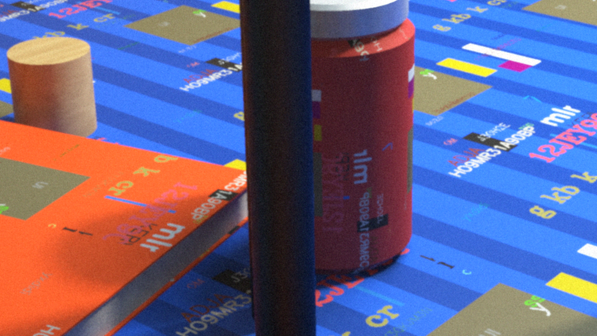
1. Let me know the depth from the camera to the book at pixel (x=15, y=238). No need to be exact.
22 inches
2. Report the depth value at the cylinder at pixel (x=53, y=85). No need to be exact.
27 inches
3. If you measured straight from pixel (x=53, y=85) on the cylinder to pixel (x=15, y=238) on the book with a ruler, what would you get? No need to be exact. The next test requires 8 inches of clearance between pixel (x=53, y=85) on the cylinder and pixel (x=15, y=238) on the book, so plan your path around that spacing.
5 inches
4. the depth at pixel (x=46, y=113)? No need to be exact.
27 inches
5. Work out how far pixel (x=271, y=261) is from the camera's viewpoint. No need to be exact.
16 inches
